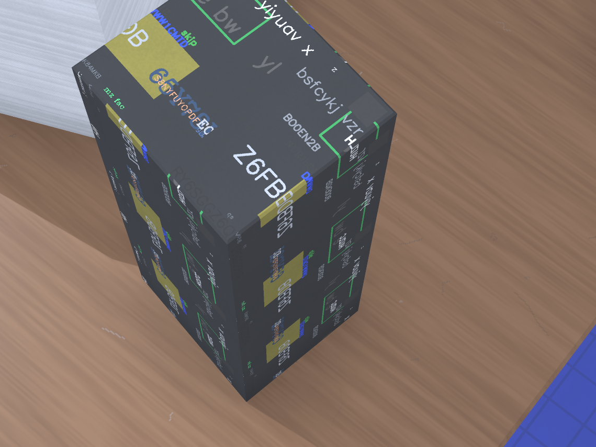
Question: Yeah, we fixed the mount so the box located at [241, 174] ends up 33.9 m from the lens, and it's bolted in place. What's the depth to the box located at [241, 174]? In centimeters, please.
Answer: That 33.9 m doesn't fit this picture. I'd estimate 33.9 cm.

